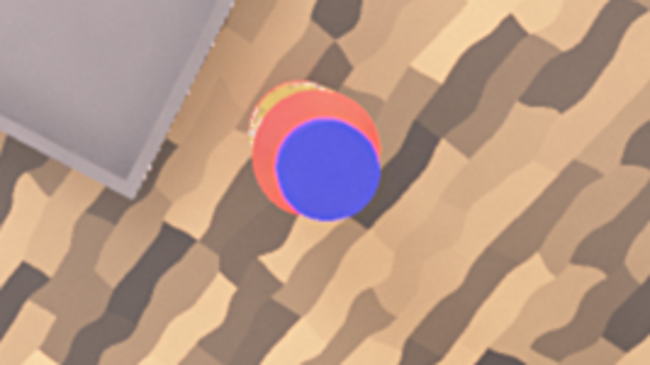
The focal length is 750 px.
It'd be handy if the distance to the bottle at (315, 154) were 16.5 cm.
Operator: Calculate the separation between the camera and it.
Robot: 22.7 cm.
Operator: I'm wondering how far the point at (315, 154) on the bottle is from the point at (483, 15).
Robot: 15.3 cm.
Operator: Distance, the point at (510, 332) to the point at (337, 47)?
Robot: 15.7 cm.
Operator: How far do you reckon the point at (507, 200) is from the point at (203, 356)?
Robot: 15.9 cm.
